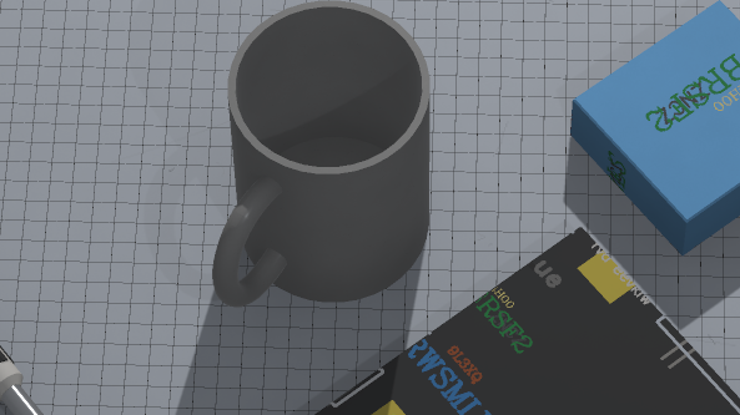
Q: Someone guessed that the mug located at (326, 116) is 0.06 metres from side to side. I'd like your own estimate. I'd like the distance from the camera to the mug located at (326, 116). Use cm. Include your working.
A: Actual size: about 7.5 cm
Endpoints: (233, 153), (428, 155)
Size in the image = sqrt((428 - 233)^2 + (155 - 153)^2) = 195 px
Focal length: about 3690 px
Distance from the camera = focal length * actual size / size in the image = 3690 * 7.5 / 195 = 141.9 cm
